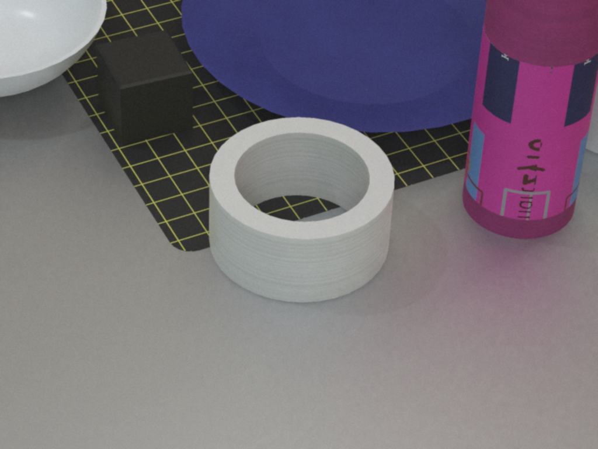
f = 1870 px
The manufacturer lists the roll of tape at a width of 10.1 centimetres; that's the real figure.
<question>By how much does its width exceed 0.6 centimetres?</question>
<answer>9.5 centimetres</answer>
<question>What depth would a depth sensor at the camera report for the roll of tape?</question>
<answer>about 100.5 centimetres</answer>
